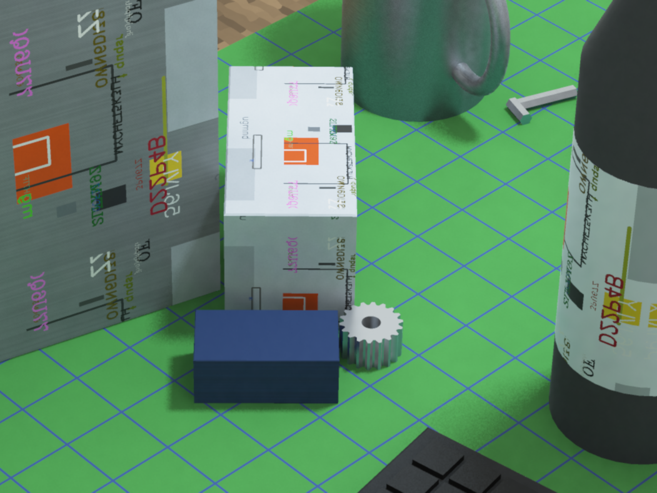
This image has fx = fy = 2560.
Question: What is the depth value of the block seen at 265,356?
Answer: 113.4 centimetres

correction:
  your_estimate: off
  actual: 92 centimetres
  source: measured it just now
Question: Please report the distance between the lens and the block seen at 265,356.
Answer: 92 centimetres

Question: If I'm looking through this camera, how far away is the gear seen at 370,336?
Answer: 94.2 centimetres

